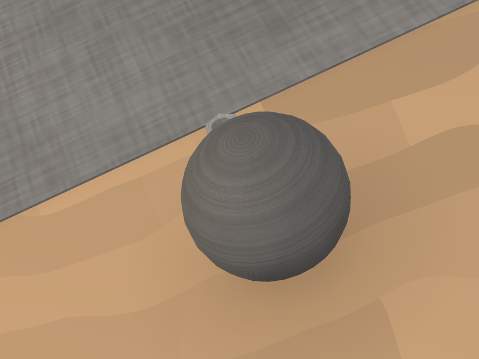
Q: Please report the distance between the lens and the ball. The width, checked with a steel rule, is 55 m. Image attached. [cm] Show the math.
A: 55 m can't be right, so I'll go by the picture.
True size ≈ 5.5 cm
Edge pixels: (191, 233), (342, 158)
Size in pixels = √((342 - 191)² + (233 - 158)²) = 169 px
Focal length ≈ 1050 px
Depth = focal length · true size / size in pixels = 1050 · 5.5 / 169 = 34.2 cm
